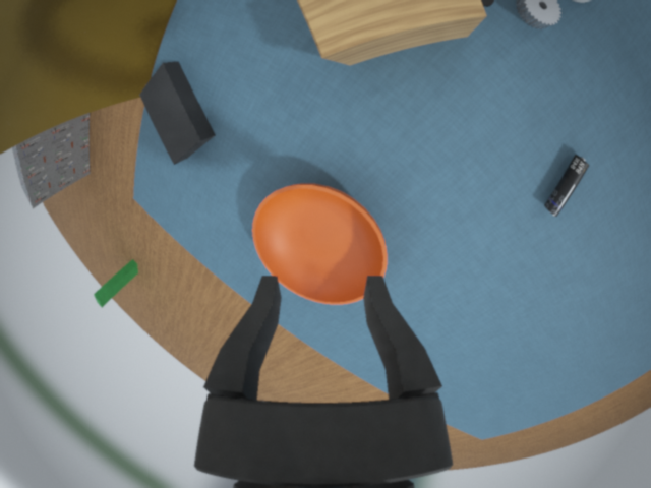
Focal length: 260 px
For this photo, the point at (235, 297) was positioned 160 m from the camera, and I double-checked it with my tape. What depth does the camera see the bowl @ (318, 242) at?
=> 24.6 cm.
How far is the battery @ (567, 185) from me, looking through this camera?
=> 12.8 cm.
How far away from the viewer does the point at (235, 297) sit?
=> About 156.7 cm, going by the photo. Is 160 m a typo?
